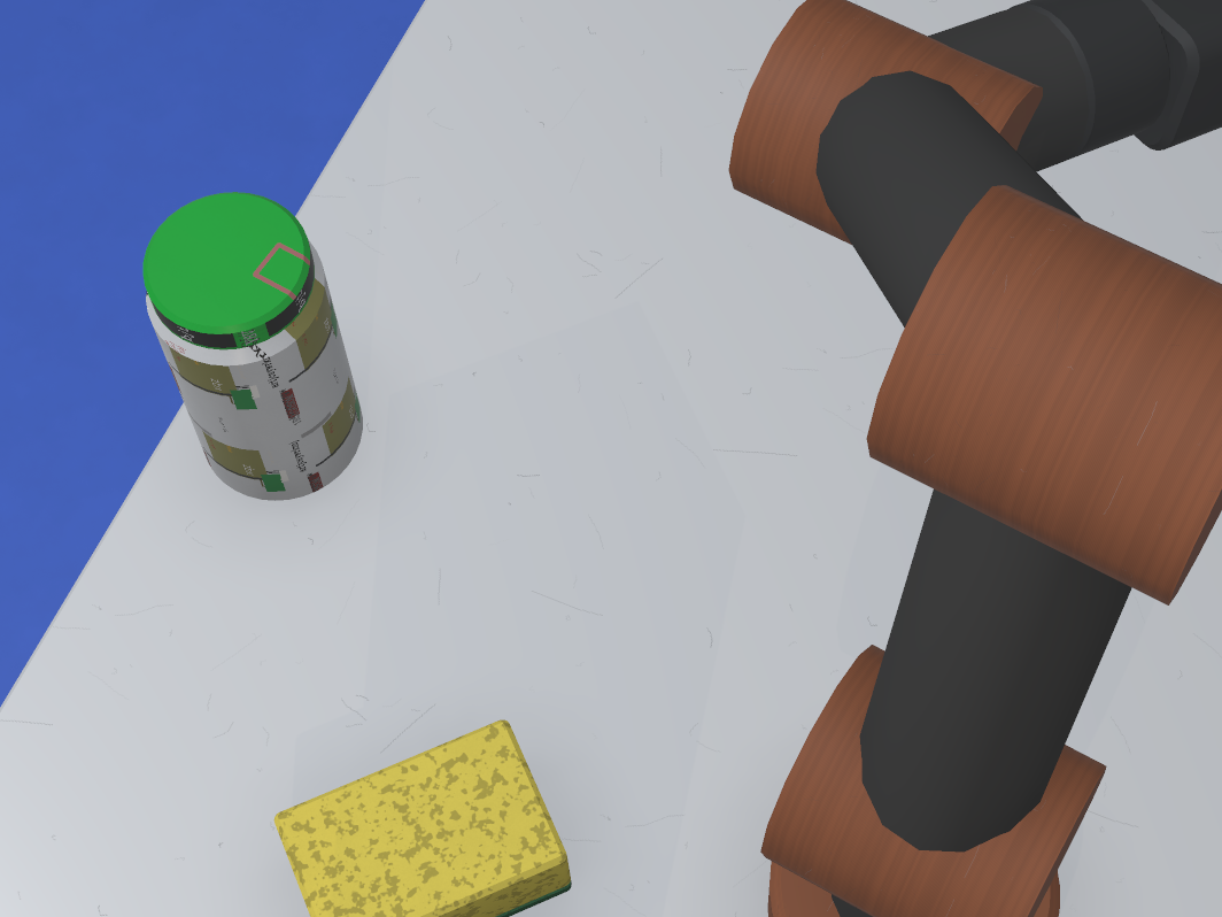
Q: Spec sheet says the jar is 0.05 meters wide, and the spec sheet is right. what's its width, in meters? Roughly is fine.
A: 0.05
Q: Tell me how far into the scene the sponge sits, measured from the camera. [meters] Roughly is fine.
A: 0.67
